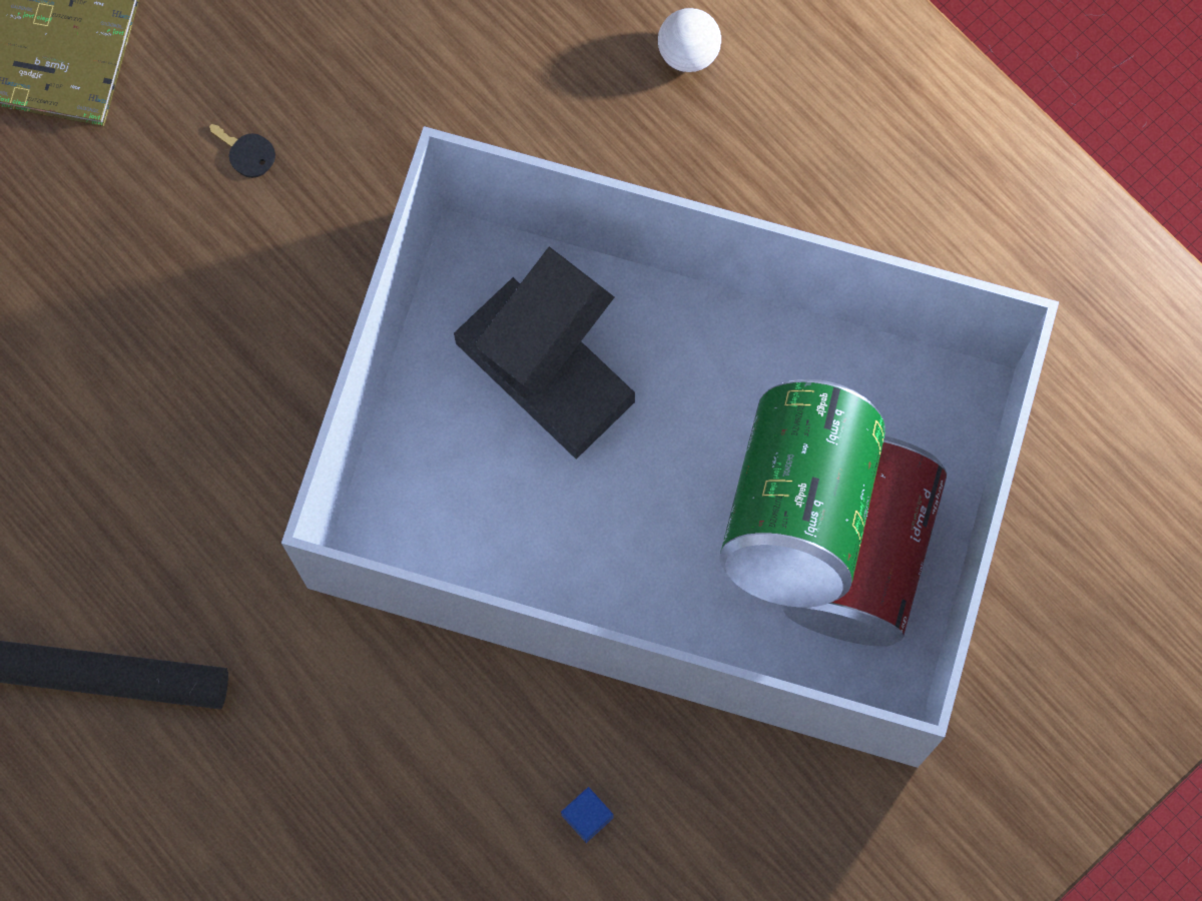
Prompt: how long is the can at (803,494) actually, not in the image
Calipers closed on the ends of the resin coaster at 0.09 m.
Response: 0.13 m

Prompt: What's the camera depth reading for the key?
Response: 1.53 m

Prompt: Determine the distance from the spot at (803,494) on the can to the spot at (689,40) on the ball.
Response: 0.35 m

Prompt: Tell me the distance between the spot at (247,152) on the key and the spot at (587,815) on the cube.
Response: 0.47 m

